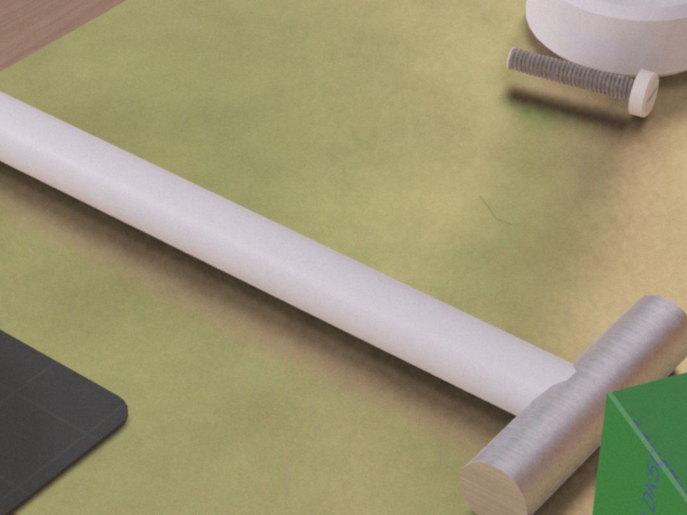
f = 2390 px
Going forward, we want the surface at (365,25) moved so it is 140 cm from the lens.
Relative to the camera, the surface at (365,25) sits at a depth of 103.6 cm.
